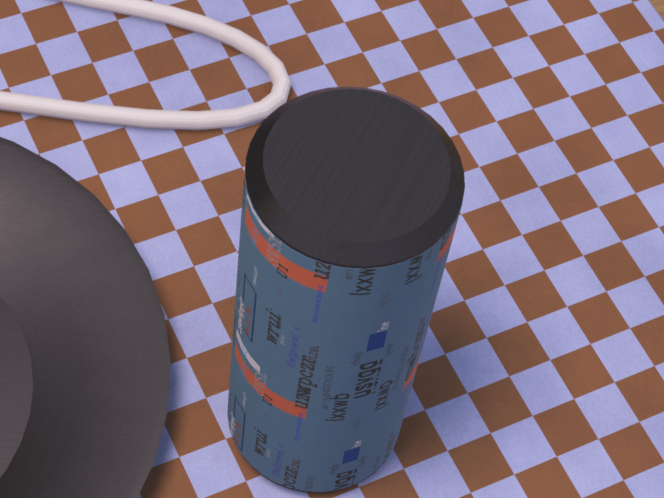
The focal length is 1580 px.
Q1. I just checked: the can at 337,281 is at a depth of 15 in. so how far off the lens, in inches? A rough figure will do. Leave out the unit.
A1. 15

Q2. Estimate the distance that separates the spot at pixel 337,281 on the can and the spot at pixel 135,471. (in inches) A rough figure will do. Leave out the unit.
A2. 5

